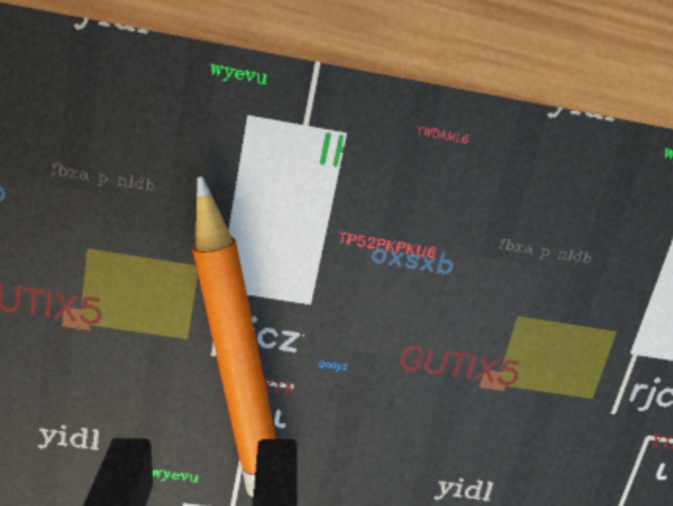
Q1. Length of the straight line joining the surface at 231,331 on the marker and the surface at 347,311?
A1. 1.7 in

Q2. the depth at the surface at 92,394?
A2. 9.3 in

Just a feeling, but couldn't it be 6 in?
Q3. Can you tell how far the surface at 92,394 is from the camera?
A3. 9.3 in

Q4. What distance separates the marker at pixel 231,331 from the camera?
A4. 8.5 in

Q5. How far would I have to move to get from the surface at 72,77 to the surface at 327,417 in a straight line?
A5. 5.8 in

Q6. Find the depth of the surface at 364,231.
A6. 8.8 in

